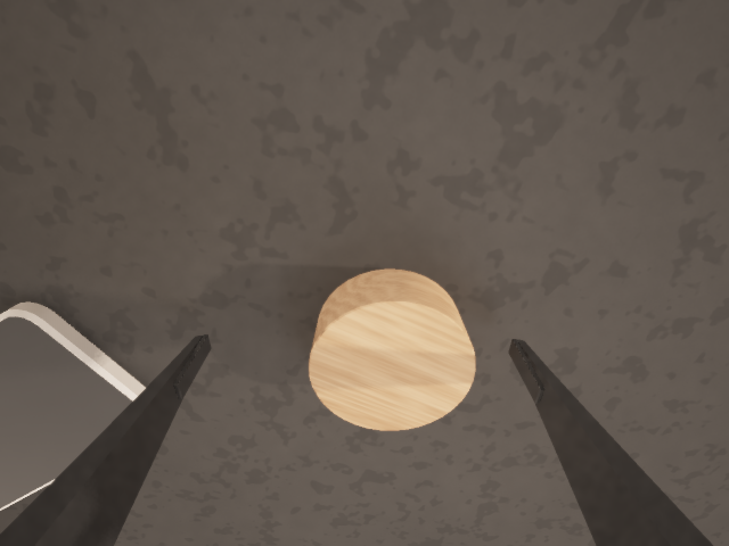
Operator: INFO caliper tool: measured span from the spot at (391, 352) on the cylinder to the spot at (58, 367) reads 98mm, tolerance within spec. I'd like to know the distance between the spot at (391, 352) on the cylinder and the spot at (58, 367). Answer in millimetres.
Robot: Straight line: 98mm.
